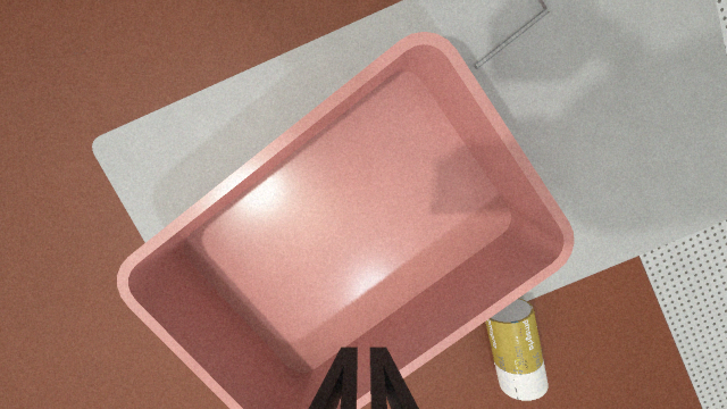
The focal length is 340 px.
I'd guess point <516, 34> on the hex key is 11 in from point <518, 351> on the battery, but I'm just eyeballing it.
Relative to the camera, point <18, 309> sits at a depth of 9.4 in.
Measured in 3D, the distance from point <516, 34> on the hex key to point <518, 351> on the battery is 8.2 in.
